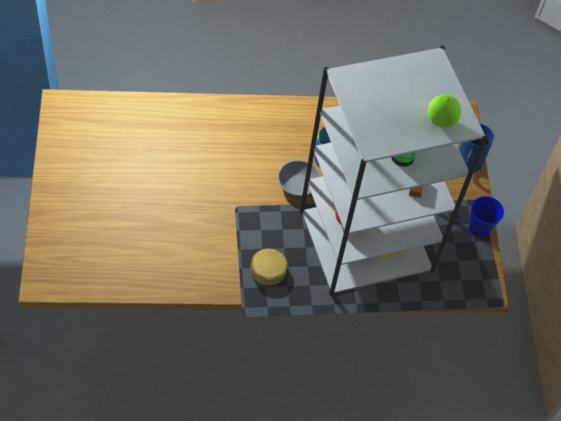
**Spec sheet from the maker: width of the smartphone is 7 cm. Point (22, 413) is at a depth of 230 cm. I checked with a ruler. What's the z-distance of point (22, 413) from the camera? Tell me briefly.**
Using the given value, 230 cm.

